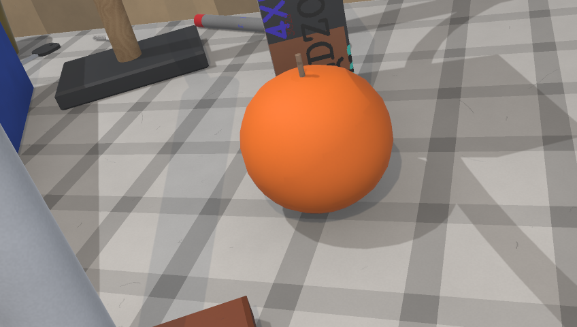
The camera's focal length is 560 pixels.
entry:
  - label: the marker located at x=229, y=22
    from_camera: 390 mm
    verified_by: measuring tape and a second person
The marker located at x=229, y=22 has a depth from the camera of 390 mm.
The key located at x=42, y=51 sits 440 mm from the camera.
